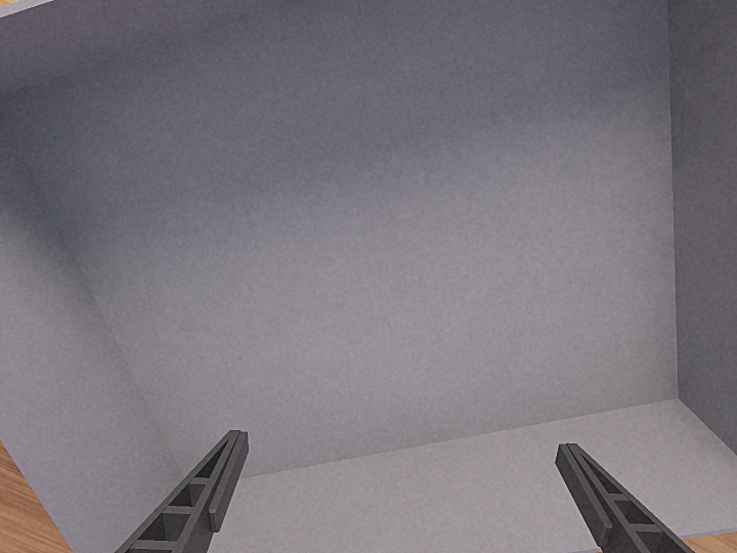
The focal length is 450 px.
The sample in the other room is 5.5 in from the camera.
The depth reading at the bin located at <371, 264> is 9.6 in.
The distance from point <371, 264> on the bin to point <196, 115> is 4.5 in.
